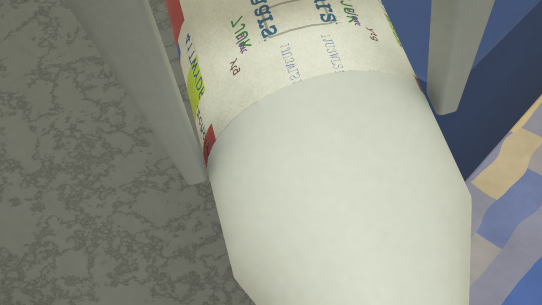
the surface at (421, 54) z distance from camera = 1106 millimetres
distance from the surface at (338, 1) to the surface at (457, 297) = 98 millimetres
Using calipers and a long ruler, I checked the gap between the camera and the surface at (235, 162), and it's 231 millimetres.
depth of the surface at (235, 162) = 231 millimetres
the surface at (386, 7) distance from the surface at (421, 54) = 114 millimetres
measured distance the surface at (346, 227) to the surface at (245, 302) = 1411 millimetres
